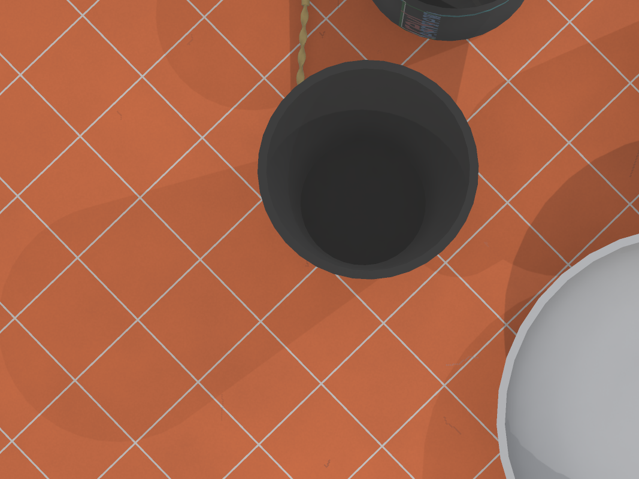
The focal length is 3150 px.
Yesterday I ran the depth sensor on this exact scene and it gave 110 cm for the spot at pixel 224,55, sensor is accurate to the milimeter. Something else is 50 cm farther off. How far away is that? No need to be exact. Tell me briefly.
It works out to 160 cm.
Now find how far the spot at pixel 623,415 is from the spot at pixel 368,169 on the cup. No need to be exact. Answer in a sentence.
The segment joining the spot at pixel 368,169 on the cup and the spot at pixel 623,415 has a length of 12 cm.
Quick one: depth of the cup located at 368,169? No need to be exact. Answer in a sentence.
The z-distance from the camera to the cup located at 368,169 is 109 cm.
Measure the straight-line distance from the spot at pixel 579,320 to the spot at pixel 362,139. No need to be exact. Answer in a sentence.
As the crow flies, the spot at pixel 579,320 to the spot at pixel 362,139 is 10 cm.
